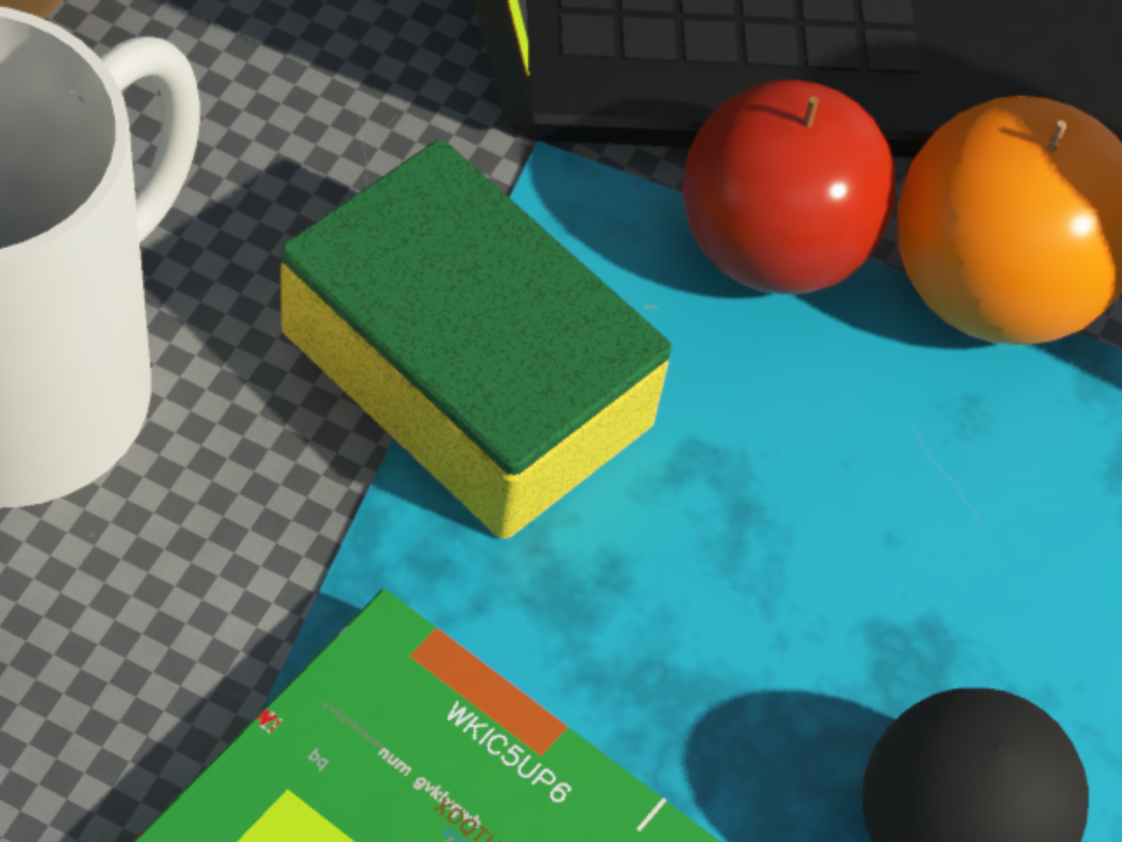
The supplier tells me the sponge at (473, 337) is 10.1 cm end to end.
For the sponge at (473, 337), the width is 6.9 cm.
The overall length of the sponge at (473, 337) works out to 10.1 cm.
